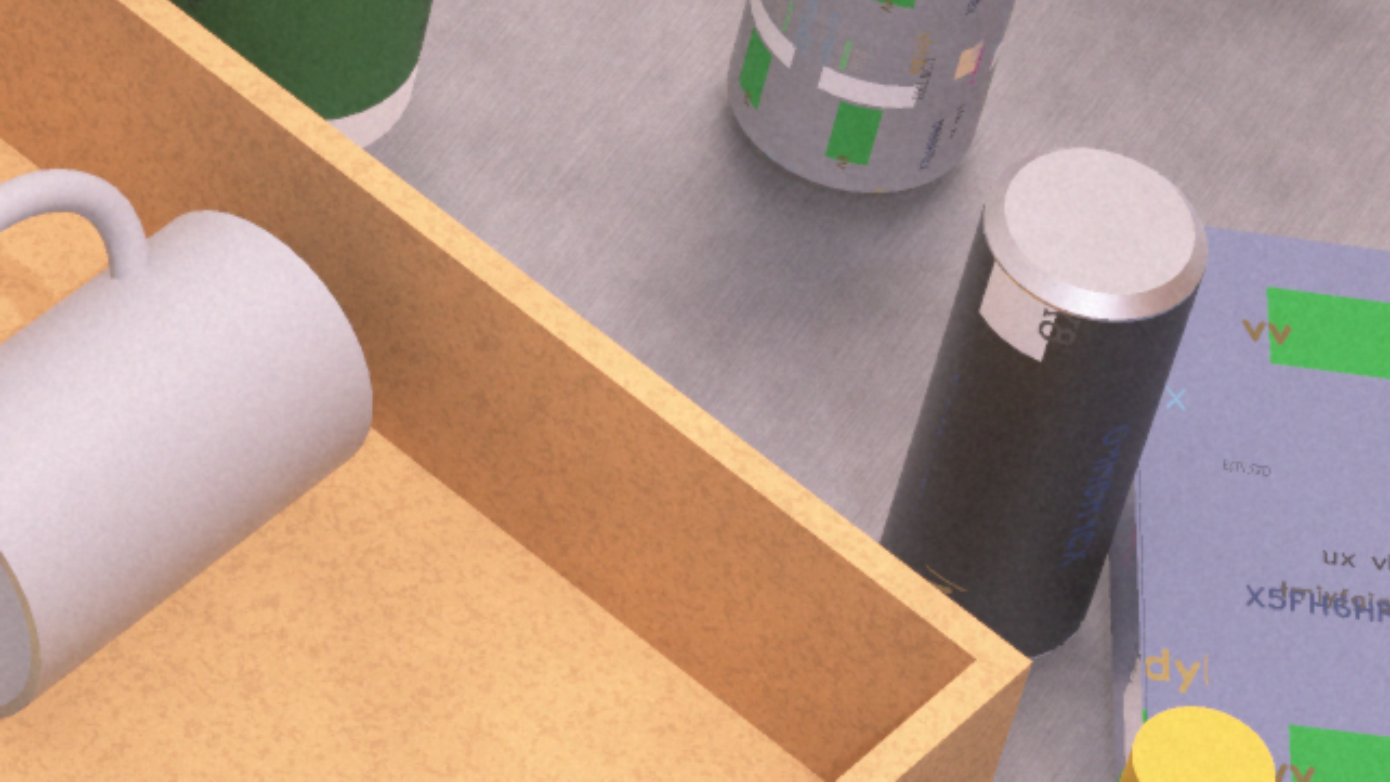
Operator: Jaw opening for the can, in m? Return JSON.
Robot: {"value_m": 0.05}
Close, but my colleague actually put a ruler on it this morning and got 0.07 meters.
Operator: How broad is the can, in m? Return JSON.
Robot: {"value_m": 0.07}
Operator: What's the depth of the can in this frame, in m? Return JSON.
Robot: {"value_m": 2.3}
